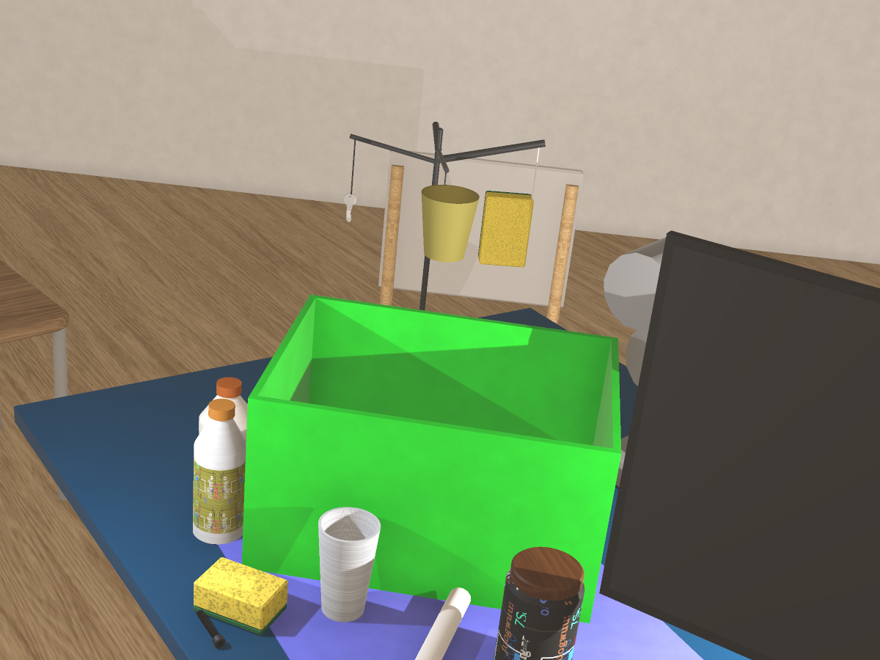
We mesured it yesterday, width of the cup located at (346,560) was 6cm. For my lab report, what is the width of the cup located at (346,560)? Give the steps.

Real size = 6.0 cm (as stated)
There's nothing to calculate: the width is 6.0 cm.
